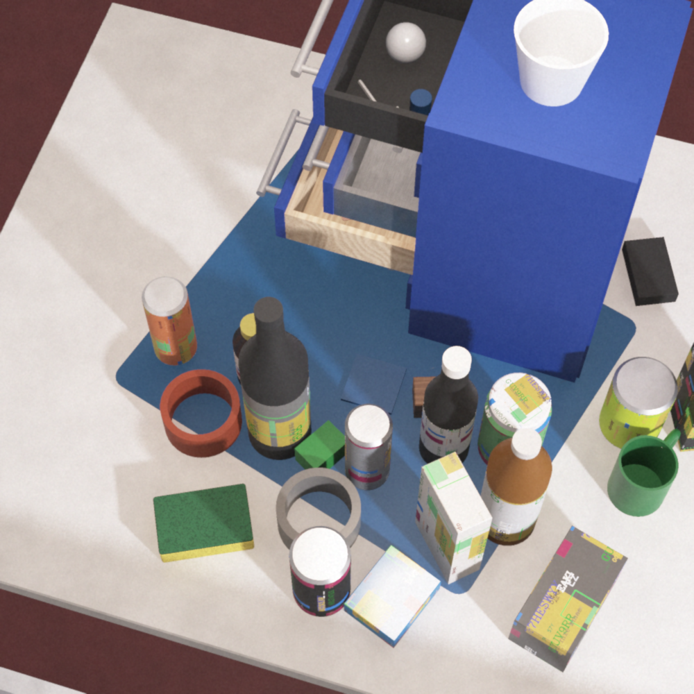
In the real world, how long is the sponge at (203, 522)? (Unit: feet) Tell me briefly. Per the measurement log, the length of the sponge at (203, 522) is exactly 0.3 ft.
0.3 ft end to end.
